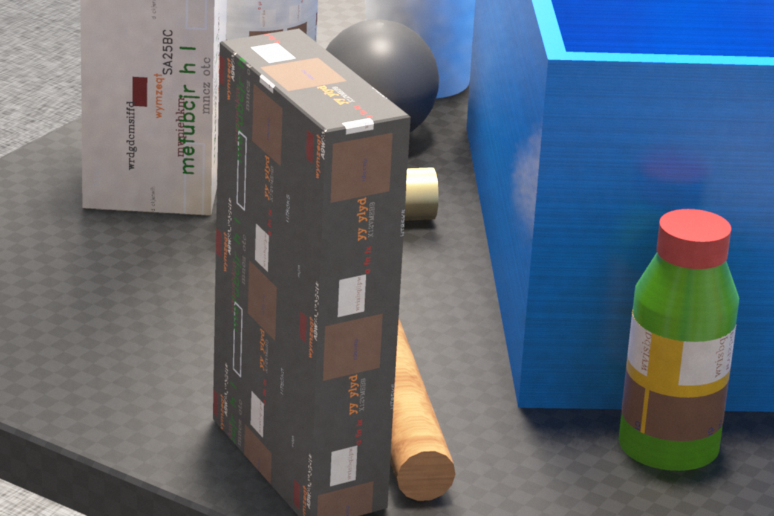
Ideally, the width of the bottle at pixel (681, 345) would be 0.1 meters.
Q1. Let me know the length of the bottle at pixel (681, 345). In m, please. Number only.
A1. 0.11

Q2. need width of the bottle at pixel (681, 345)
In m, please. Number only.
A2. 0.04

